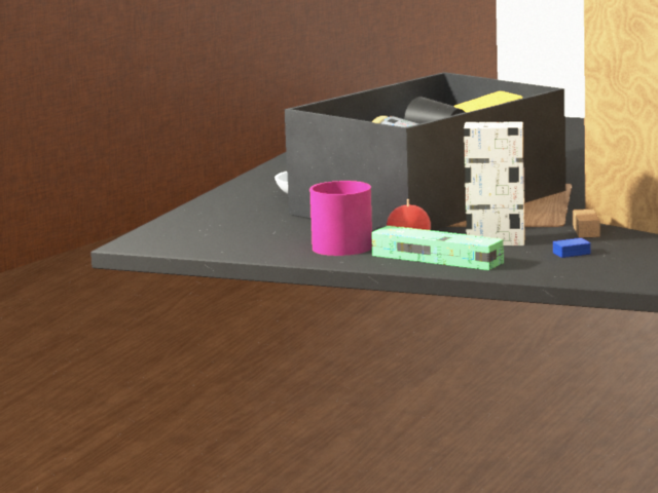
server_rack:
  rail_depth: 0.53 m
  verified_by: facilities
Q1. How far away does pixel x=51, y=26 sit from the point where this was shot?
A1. 7.35 m

